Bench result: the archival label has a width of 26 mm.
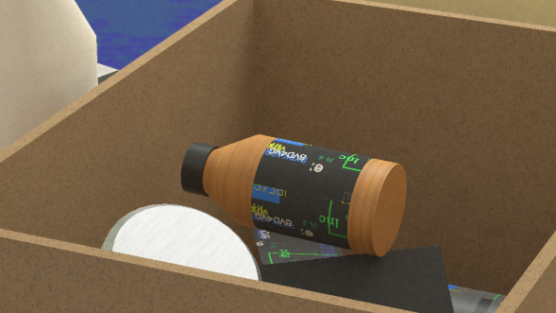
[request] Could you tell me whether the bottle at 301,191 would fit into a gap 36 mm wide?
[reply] No
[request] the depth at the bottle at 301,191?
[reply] Approx. 1101 mm
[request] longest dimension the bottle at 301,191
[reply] Approx. 129 mm
